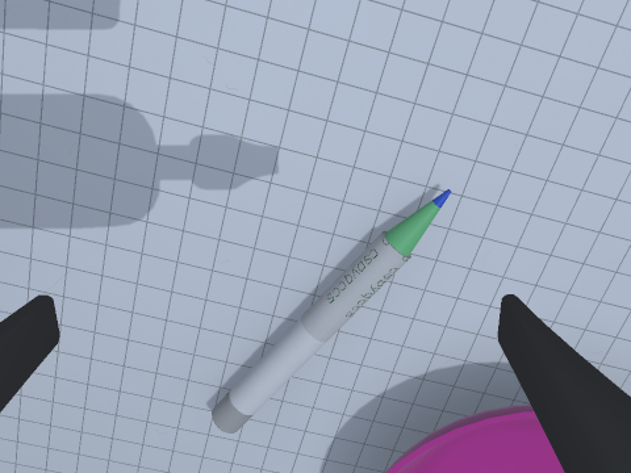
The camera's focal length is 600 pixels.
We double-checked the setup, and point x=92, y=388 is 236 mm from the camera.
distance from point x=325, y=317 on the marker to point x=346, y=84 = 78 mm.
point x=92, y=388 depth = 236 mm.
